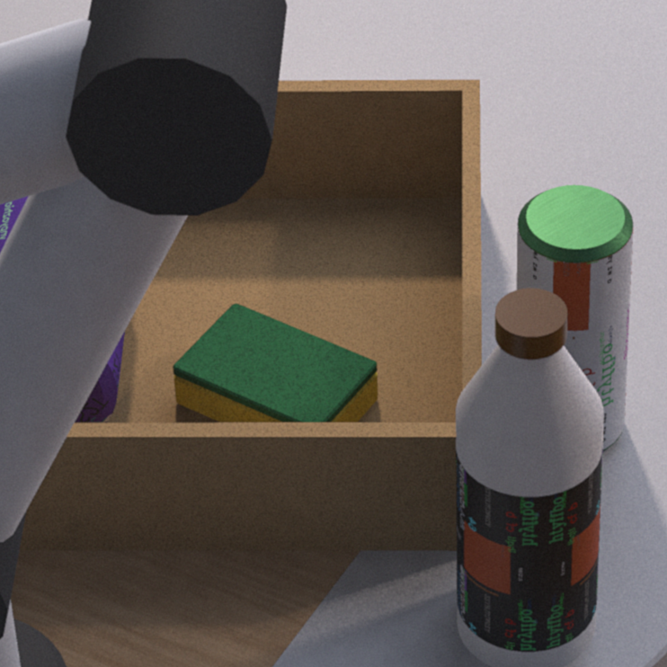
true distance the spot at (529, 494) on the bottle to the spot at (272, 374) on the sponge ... 0.22 meters
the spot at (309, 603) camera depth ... 1.42 meters
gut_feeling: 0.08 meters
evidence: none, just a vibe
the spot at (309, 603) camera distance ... 1.42 meters
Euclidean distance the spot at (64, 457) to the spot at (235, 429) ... 0.08 meters
